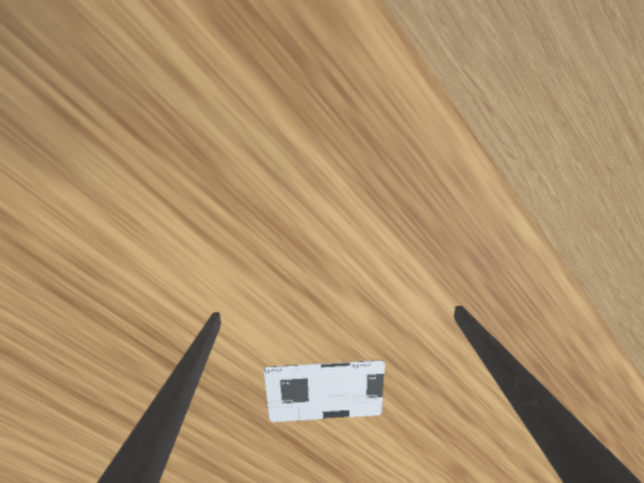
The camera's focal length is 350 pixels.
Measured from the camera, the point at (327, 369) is 24.8 cm away.
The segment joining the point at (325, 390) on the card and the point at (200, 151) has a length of 18.5 cm.
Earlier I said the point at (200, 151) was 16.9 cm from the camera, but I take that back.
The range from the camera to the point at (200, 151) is 18.4 cm.
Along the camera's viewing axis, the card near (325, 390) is 25.6 cm out.
